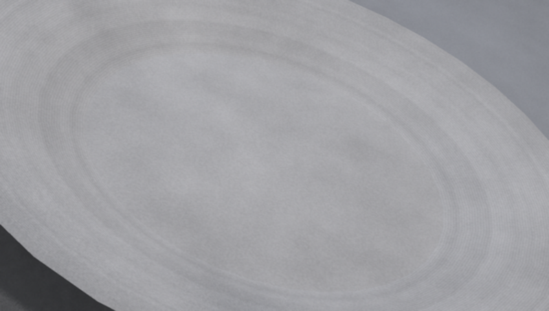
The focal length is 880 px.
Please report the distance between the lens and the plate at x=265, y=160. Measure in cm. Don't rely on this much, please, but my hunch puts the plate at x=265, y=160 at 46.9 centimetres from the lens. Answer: 29.1 cm.
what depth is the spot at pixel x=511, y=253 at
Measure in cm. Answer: 27.7 cm.
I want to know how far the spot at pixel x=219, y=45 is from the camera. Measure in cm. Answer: 34 cm.
